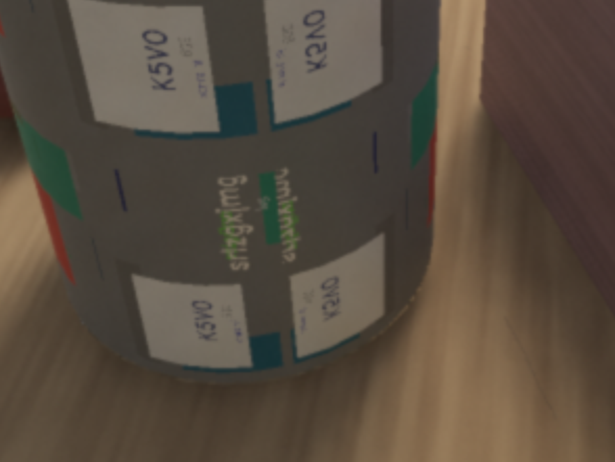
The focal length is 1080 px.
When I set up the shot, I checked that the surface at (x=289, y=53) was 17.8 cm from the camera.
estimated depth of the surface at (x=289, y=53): 17.8 cm.
